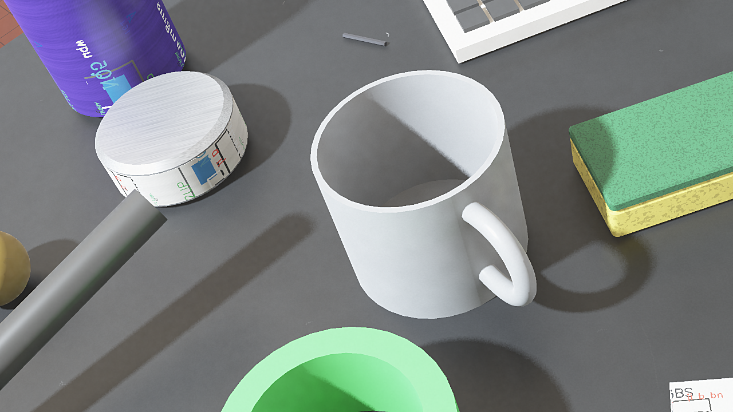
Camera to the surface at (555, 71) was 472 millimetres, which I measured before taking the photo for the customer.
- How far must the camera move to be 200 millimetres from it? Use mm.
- 272 millimetres
